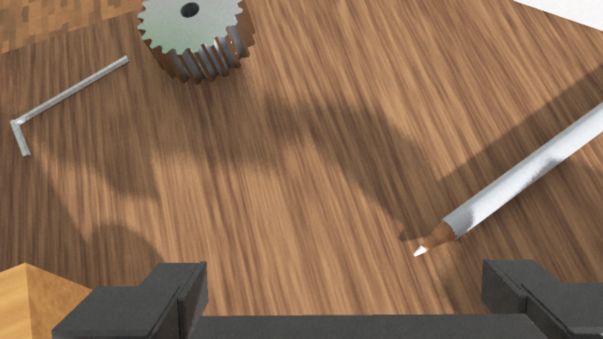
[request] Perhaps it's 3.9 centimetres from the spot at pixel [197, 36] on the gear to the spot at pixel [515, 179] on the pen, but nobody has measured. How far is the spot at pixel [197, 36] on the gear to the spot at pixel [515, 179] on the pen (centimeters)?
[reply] approx. 14.4 centimetres
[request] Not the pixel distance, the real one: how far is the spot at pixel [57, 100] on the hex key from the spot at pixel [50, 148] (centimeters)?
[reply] approx. 2.5 centimetres
